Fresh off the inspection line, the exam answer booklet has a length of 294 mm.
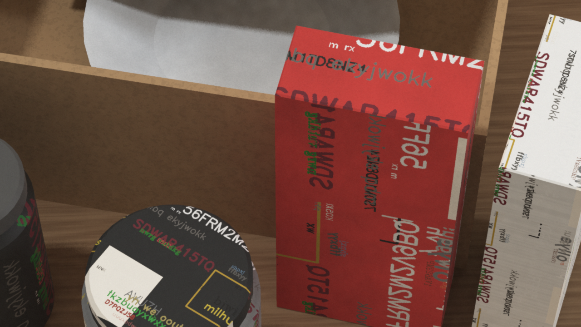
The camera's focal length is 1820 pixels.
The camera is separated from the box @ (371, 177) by 823 mm.
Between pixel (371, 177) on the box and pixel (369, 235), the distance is 49 mm.
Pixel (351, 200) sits 842 mm from the camera.
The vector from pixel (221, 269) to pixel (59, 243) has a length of 182 mm.
